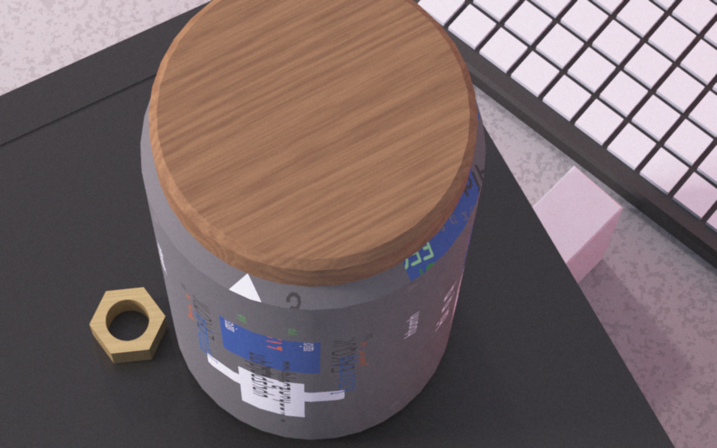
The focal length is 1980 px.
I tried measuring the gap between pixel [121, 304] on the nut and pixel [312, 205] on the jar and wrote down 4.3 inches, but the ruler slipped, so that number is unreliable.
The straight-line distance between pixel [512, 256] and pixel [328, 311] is 5.8 inches.
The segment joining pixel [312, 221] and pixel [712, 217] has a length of 19.2 inches.
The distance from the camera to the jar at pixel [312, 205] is 17.6 inches.
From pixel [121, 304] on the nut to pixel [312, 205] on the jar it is 5.9 inches.
